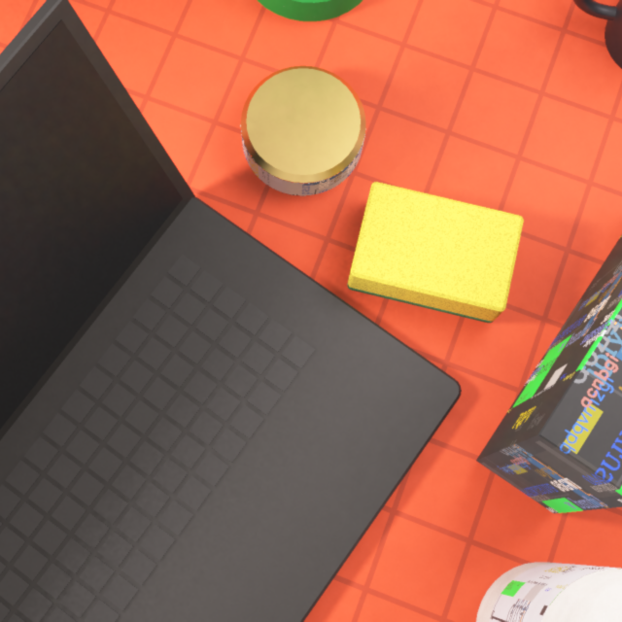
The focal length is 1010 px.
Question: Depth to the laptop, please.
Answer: about 66.5 centimeters

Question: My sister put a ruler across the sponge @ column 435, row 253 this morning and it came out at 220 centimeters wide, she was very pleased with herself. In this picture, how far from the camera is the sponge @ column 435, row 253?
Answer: about 65.7 centimeters

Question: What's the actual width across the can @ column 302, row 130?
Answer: about 8.3 centimeters

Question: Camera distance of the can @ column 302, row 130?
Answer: about 68.1 centimeters

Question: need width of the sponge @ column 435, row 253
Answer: That 220 centimeters doesn't fit this picture. I'd estimate 10.1 centimeters.

